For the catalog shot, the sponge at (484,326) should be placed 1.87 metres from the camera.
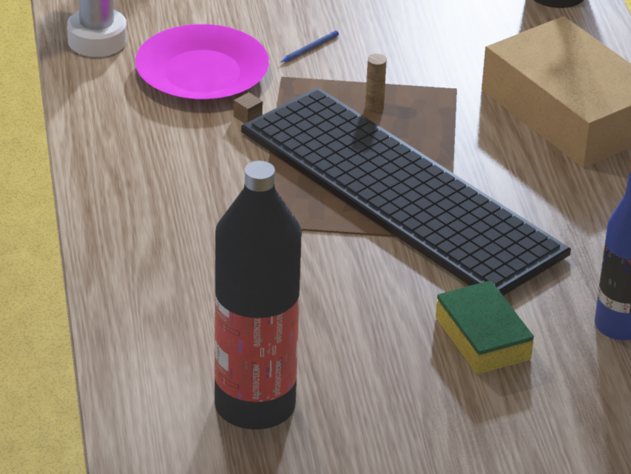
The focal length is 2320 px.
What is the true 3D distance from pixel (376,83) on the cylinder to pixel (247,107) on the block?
The straight-line distance between pixel (376,83) on the cylinder and pixel (247,107) on the block is 0.16 metres.
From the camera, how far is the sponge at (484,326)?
The sponge at (484,326) has a depth from the camera of 2.56 metres.
